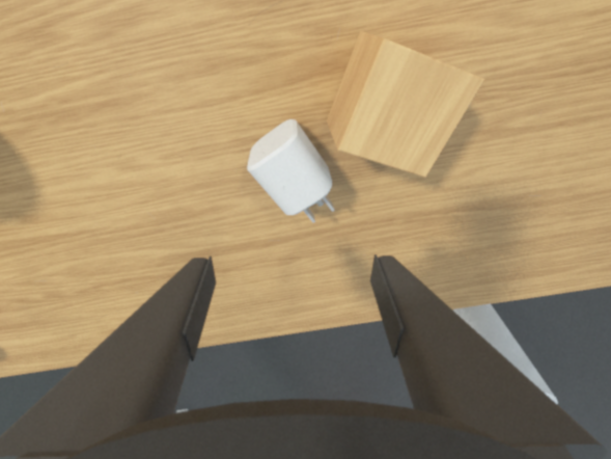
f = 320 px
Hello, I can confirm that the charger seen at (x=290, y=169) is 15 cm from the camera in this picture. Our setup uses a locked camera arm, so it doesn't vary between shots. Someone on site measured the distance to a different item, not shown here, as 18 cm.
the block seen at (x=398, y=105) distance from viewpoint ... 13 cm
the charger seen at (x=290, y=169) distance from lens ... 15 cm
